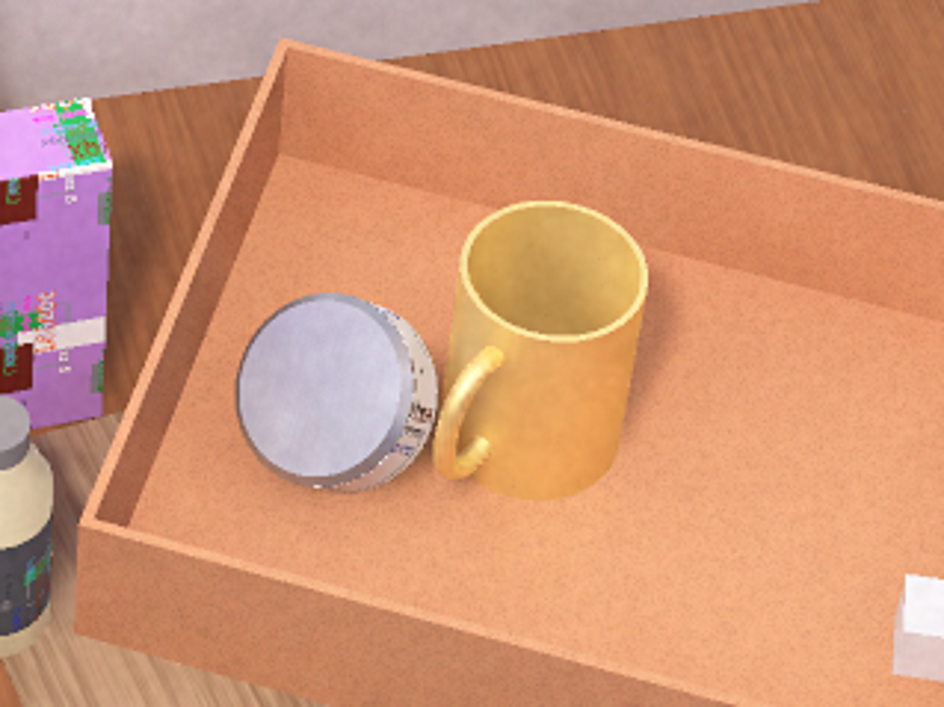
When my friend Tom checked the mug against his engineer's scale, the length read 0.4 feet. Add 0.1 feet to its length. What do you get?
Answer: 0.5 feet
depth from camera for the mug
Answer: 5.7 feet
